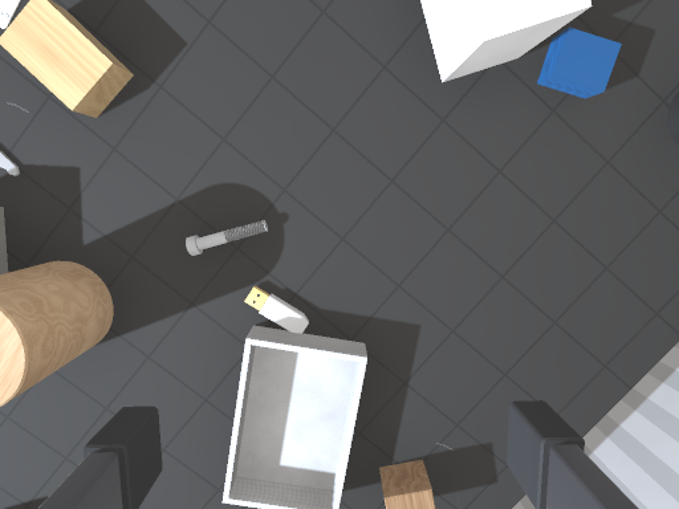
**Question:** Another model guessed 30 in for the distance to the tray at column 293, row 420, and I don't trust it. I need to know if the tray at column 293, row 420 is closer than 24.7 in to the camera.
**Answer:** Yes

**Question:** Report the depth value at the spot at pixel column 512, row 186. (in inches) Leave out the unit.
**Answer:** 10.9

